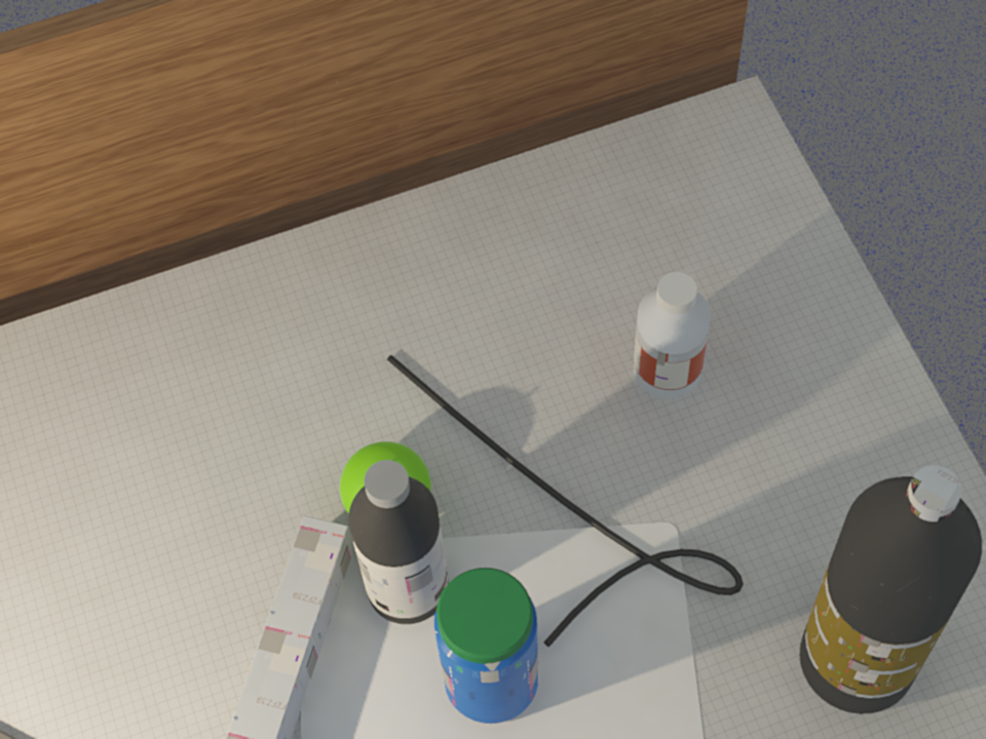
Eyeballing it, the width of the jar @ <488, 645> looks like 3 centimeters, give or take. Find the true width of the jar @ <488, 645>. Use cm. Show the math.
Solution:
Depth ≈ 120.5 cm
Endpoints: (438, 648), (537, 642)
Size in the image = √((537 - 438)² + (648 - 642)²) = 99 px
Focal length ≈ 1750 px
True size = depth · size in the image / focal length = 120.5 · 99 / 1750 = 6.8 cm
